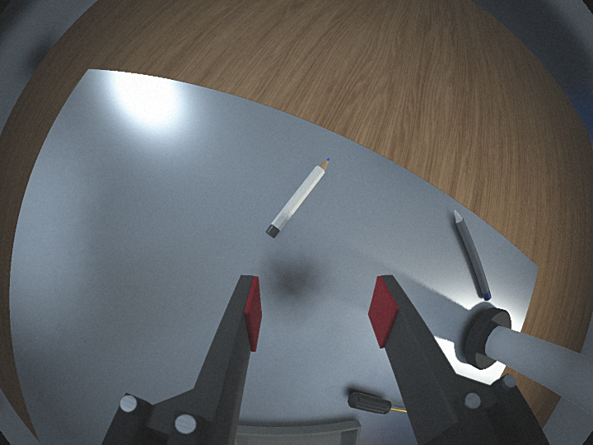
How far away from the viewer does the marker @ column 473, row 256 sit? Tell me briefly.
8.3 inches.
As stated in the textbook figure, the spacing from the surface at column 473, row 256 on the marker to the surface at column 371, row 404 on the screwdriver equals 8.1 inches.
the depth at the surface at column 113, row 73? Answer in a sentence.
The depth is 9.1 inches.
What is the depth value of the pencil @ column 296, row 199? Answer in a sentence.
That's 8.2 inches.
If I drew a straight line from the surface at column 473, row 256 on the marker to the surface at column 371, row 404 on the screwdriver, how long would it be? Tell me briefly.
According to the information above, 8.1 inches.
